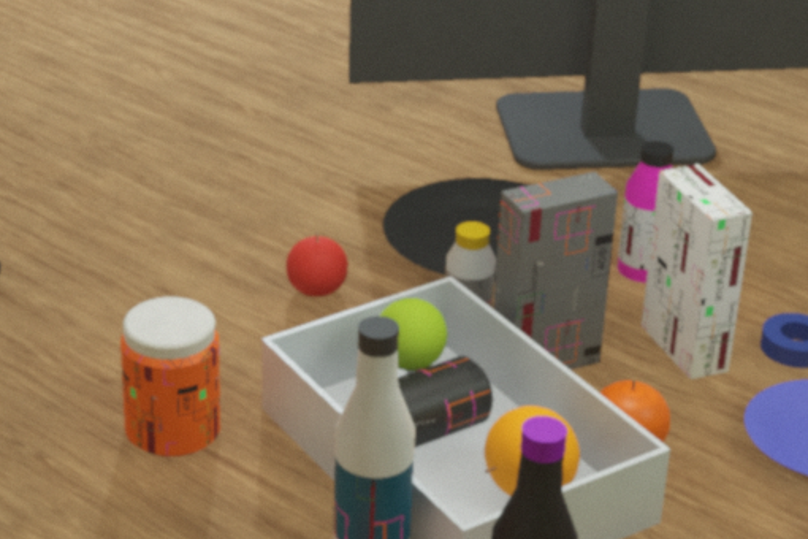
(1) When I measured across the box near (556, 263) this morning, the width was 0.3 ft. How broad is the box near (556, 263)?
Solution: It's 0.3 ft.
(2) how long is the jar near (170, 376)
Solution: It's 0.4 ft long.
